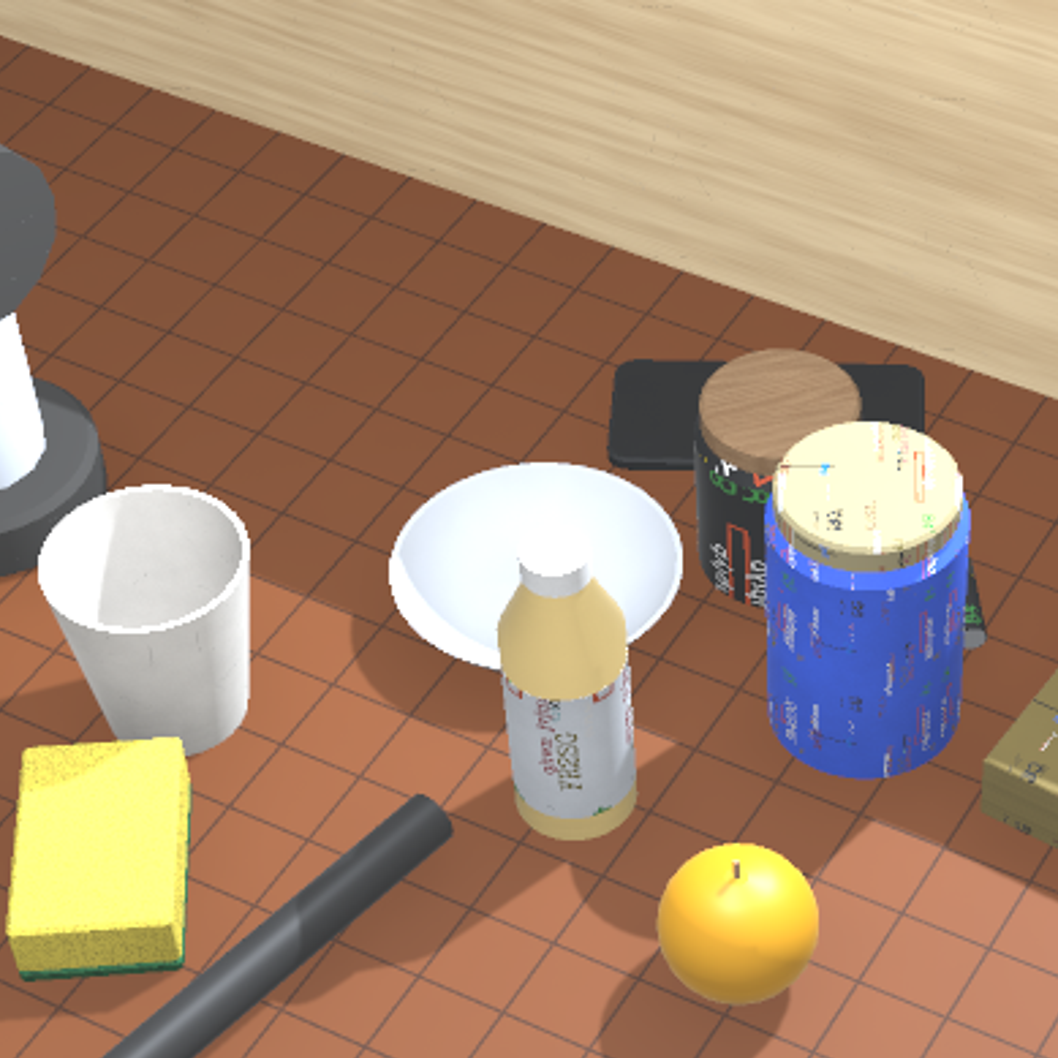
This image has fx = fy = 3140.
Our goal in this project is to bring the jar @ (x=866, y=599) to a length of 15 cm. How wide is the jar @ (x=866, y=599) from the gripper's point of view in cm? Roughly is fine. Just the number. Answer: 8
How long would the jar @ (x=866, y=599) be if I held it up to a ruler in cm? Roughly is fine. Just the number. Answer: 16
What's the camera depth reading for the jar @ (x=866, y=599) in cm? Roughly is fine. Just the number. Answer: 132
